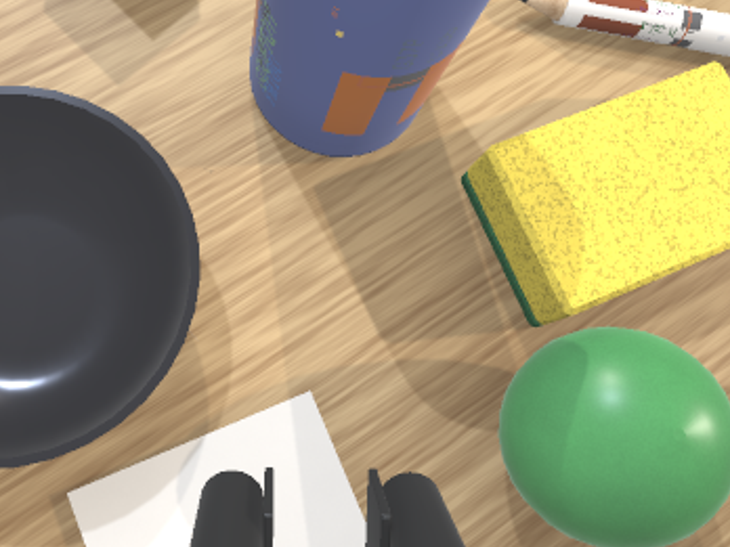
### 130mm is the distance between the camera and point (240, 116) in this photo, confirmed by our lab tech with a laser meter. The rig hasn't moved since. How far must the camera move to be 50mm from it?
80mm

